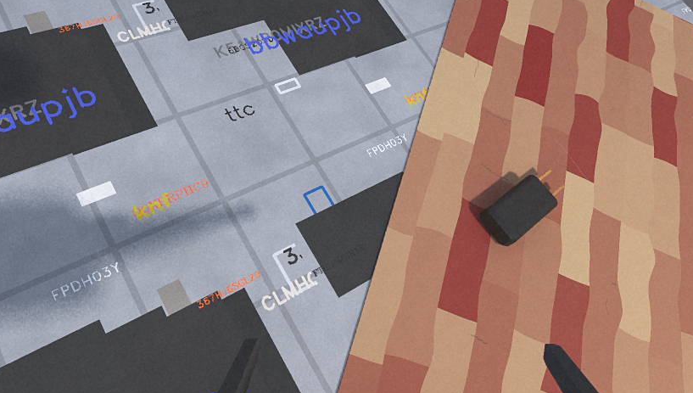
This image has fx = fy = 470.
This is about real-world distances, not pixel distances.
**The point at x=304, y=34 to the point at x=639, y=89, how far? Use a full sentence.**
Measured point to point, the point at x=304, y=34 and the point at x=639, y=89 are 10.8 inches apart.

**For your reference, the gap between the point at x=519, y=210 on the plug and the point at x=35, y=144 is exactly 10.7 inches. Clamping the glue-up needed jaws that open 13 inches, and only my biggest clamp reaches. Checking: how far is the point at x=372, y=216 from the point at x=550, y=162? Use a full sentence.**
A straight line from the point at x=372, y=216 to the point at x=550, y=162 would be 5.5 inches long.

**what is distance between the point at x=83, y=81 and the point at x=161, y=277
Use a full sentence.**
Going straight from the point at x=83, y=81 to the point at x=161, y=277 covers 4.9 inches.

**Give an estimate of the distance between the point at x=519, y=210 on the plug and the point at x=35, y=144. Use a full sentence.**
From the point at x=519, y=210 on the plug to the point at x=35, y=144 it is 10.7 inches.

